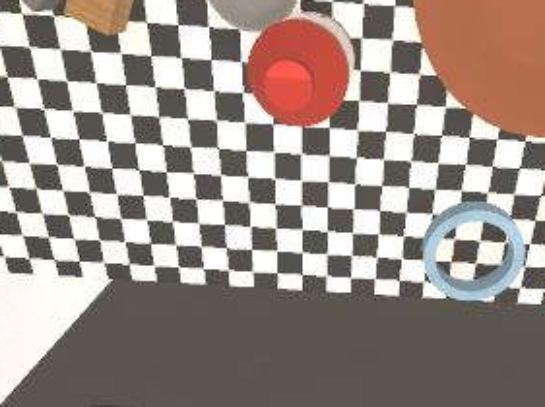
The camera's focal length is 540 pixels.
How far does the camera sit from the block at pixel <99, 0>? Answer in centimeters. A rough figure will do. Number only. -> 47
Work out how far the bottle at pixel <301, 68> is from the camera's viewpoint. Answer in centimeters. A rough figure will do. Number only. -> 35
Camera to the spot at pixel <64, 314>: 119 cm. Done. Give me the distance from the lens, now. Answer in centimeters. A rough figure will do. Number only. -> 119
